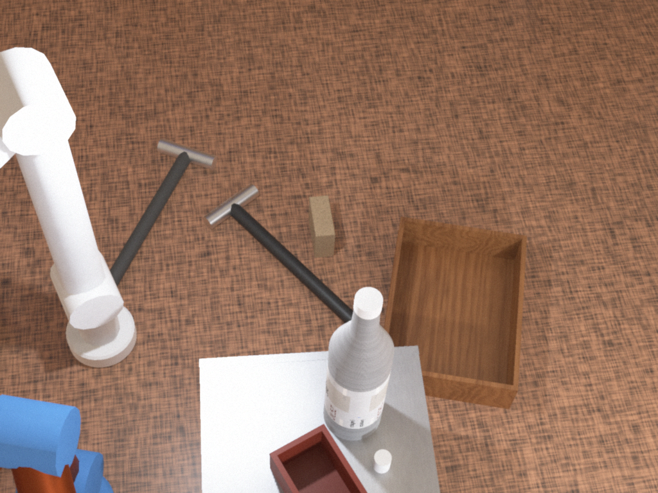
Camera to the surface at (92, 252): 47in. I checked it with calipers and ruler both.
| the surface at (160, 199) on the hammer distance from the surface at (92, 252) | 13.2in |
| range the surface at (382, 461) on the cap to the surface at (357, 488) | 2in |
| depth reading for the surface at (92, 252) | 47in |
